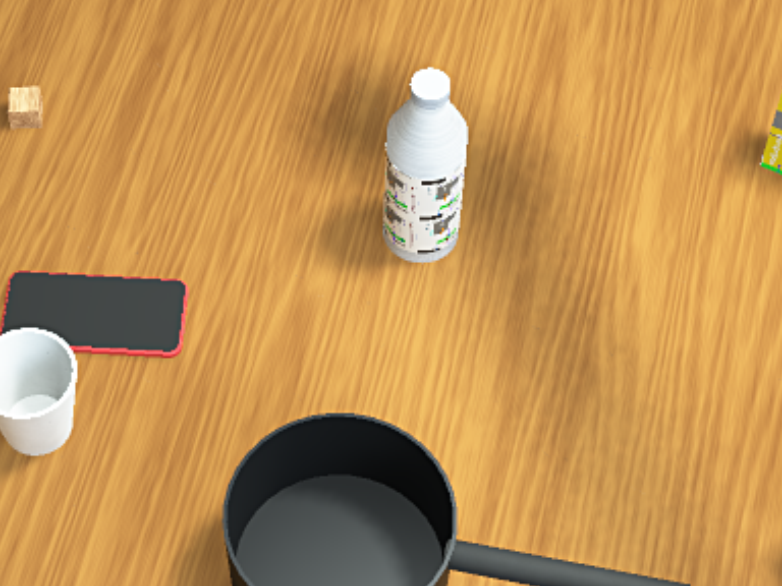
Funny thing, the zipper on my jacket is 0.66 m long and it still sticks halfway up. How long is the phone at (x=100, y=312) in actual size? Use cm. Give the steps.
Distance ≈ 172.6 cm
Opposite edges: (6, 308), (184, 319)
Span in the image = √((184 − 6)² + (319 − 308)²) = 178 px
Focal length ≈ 2100 px
Real span = distance × span in the image / focal length = 172.6 × 178 / 2100 = 14.6 cm
